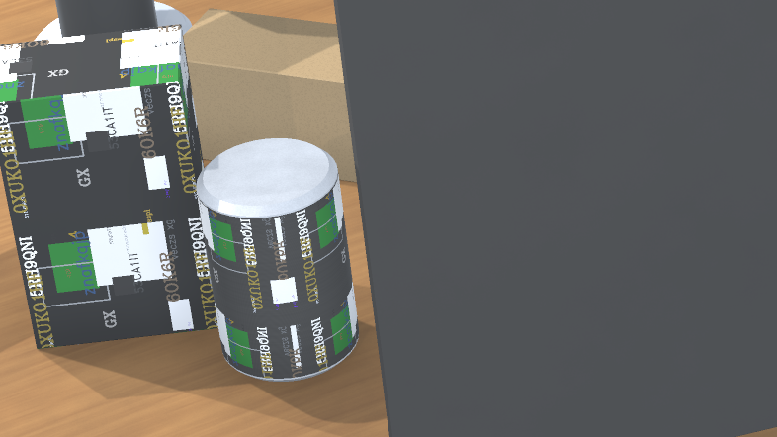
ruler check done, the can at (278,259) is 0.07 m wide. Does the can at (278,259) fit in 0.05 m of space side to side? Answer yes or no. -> no
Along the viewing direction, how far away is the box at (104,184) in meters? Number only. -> 1.43
